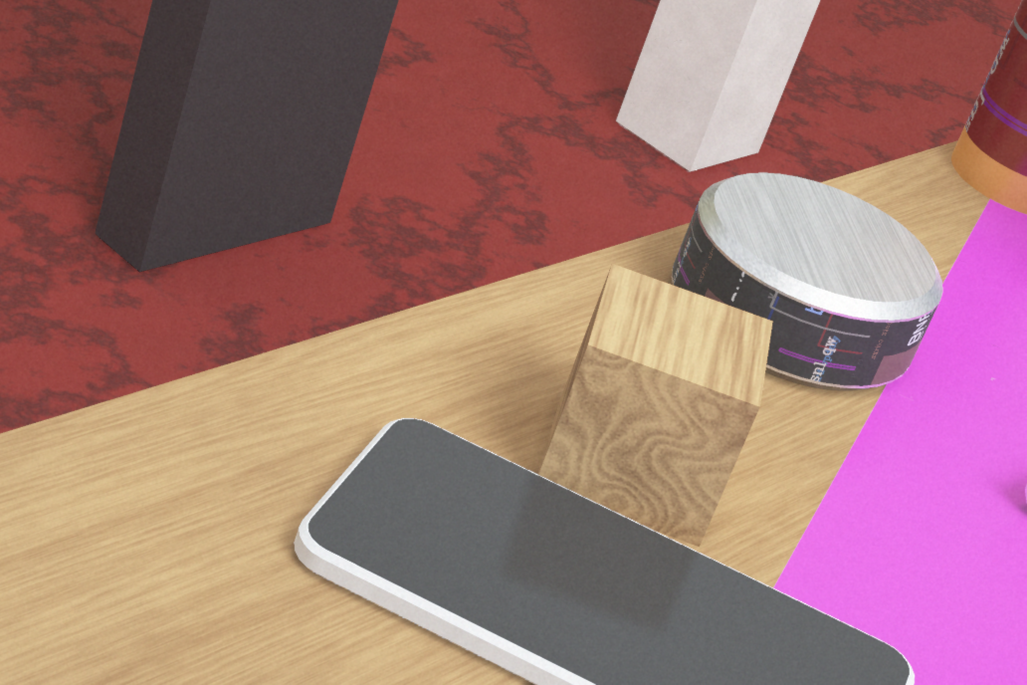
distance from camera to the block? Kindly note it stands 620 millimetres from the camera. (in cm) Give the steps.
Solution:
Depth ≈ 62.0 cm (given)
So the depth is 62.0 cm.
